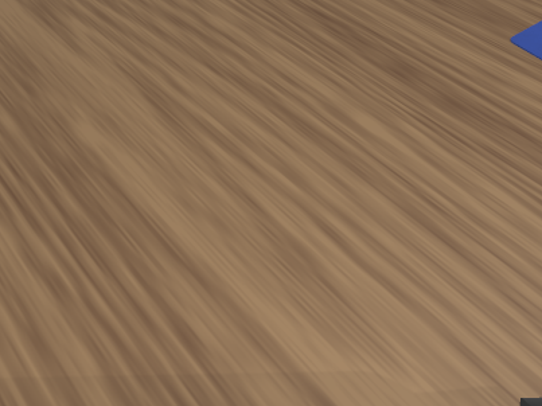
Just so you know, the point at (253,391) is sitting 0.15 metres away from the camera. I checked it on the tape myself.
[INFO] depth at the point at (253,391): 0.15 metres
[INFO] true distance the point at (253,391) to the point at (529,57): 0.208 metres
